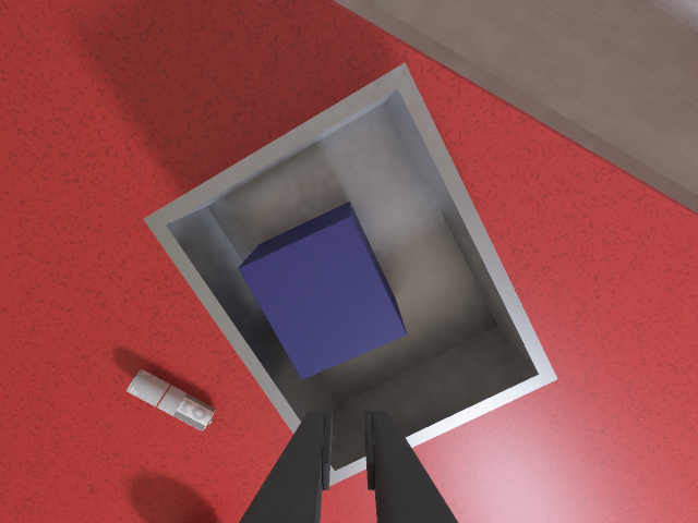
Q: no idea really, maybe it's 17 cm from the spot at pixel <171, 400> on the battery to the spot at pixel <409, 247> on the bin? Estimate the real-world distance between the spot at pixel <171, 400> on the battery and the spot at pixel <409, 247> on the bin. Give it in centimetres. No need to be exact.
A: 16 cm
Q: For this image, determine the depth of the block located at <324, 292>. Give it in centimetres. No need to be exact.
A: 19 cm
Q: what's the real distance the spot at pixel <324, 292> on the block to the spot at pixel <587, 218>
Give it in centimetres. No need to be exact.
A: 15 cm
